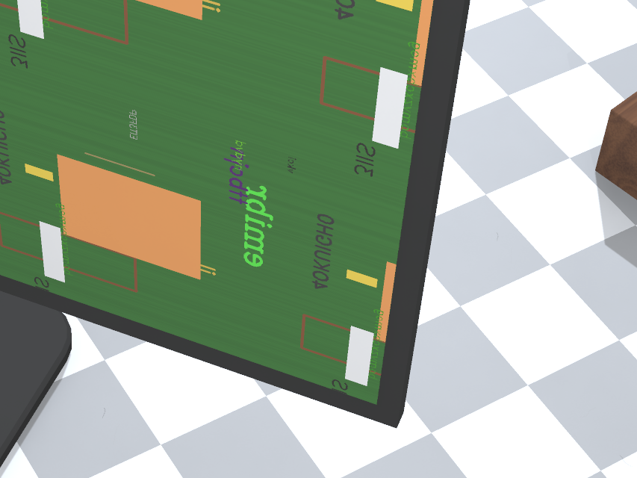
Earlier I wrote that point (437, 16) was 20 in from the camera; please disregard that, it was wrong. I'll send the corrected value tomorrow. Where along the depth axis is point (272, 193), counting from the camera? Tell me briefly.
22.3 in from the camera.
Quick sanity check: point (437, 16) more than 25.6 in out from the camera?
No.
